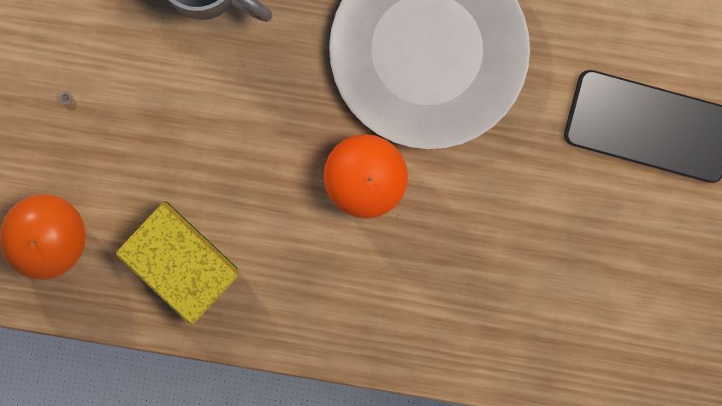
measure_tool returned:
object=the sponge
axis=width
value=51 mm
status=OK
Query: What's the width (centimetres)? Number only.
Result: 5.1
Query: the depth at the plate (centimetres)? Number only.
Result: 78.1
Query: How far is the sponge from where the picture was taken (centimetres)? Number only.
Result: 74.8
